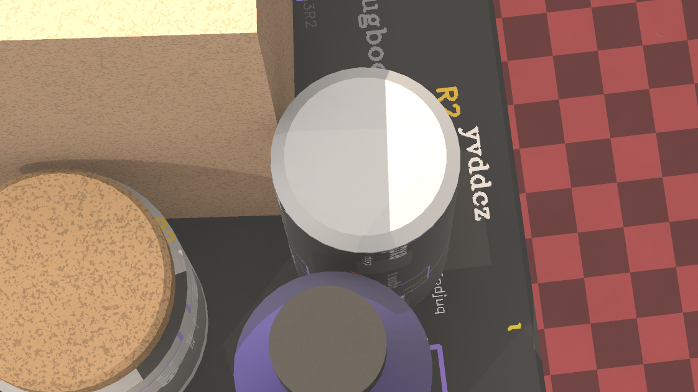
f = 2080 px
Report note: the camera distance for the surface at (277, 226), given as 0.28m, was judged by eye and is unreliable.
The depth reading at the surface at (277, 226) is 0.708m.
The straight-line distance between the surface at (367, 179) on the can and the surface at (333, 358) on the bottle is 0.066m.
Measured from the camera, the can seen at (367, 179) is 0.574m away.
